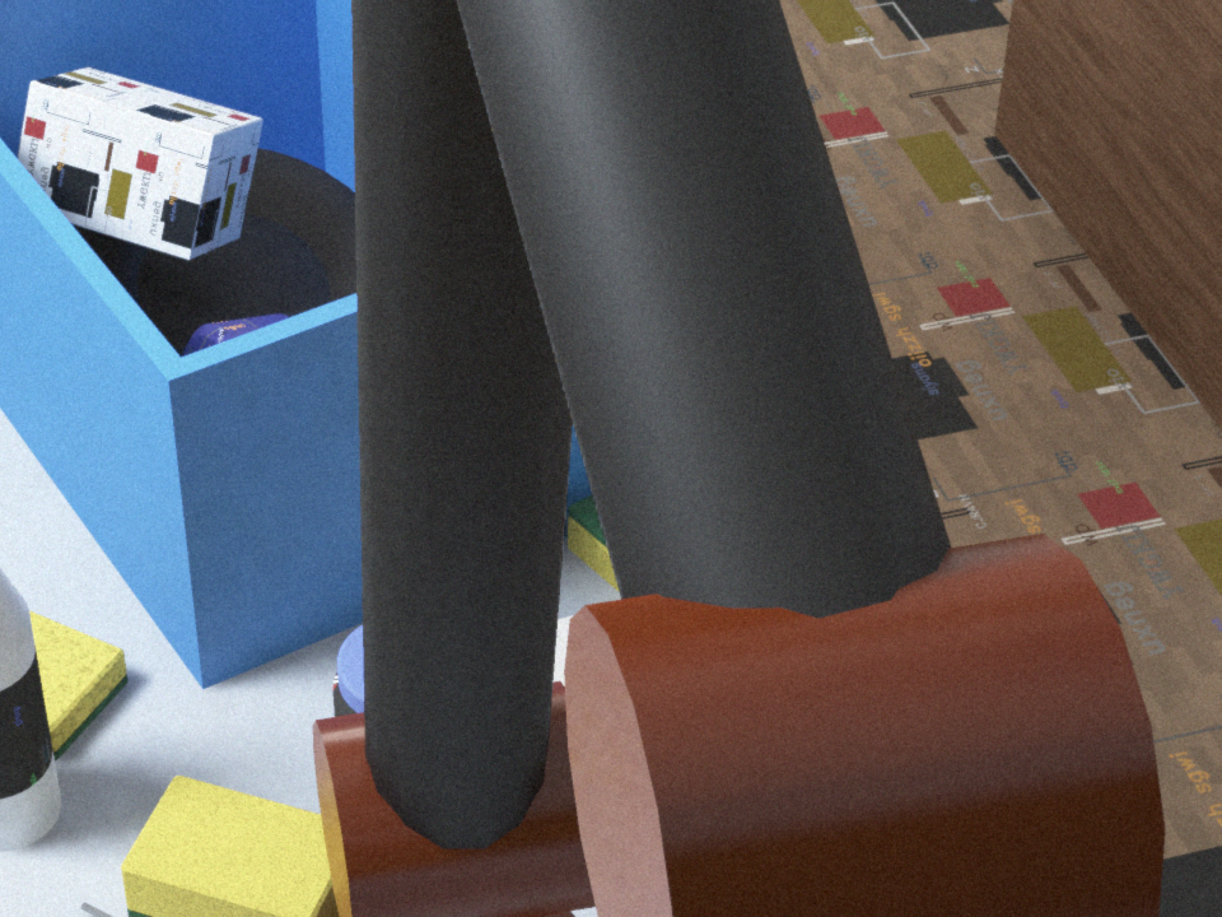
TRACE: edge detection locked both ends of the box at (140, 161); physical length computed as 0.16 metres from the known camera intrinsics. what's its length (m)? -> 0.16 metres
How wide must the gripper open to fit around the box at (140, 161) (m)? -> approximately 0.11 metres
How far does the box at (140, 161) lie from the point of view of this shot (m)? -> approximately 1.8 metres
